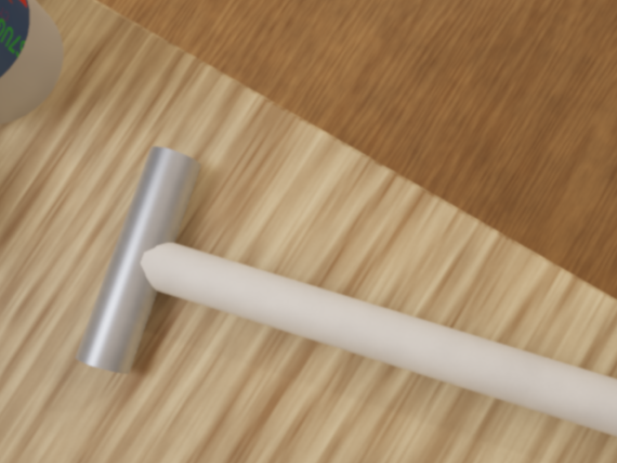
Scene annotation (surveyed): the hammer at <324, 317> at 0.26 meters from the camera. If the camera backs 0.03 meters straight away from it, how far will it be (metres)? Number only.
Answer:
0.29
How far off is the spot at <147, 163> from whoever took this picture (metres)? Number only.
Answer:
0.279
